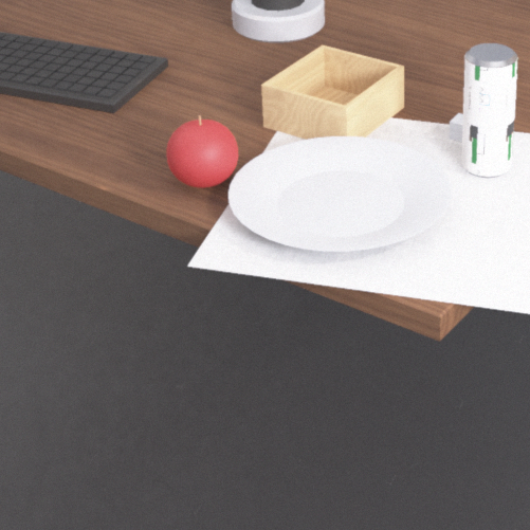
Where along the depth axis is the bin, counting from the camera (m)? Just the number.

1.54

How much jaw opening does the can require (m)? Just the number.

0.05

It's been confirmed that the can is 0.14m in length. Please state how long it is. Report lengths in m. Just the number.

0.14

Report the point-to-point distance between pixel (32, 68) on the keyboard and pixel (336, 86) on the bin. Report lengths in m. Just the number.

0.36

